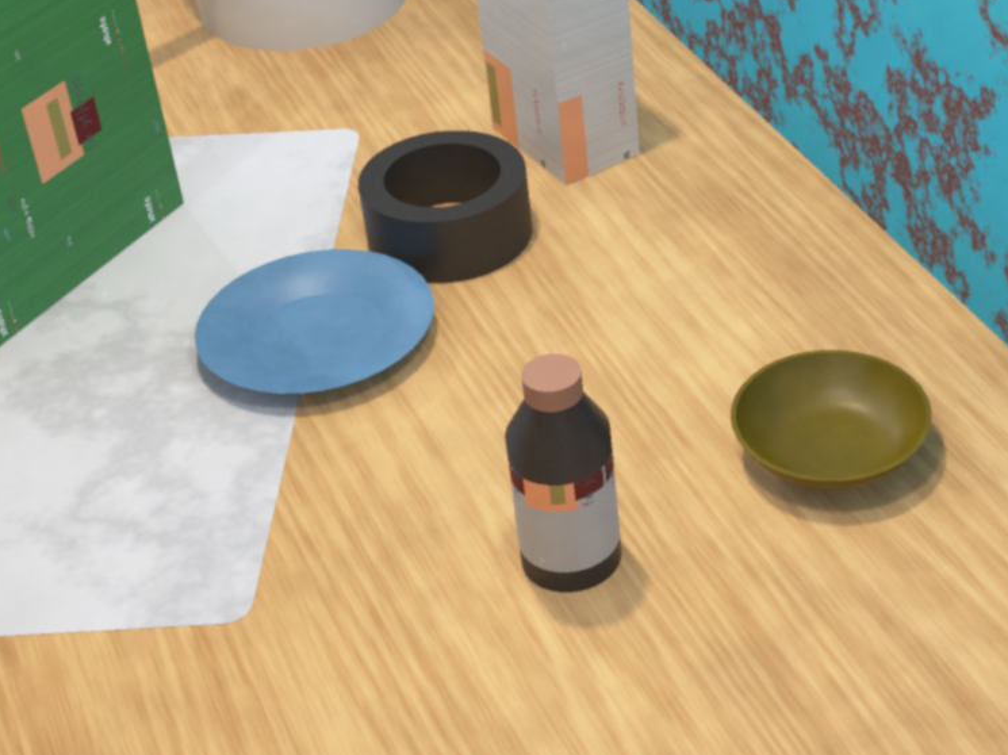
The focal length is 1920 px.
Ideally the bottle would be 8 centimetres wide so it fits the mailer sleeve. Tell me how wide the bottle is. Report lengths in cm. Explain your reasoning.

Depth ≈ 97.0 cm
Edge pixels: (511, 479), (613, 466)
Span in pixels = √((613 − 511)² + (479 − 466)²) = 103 px
True span = depth × span in pixels ÷ focal length = 97.0 × 103 ÷ 1920 = 5.2 cm
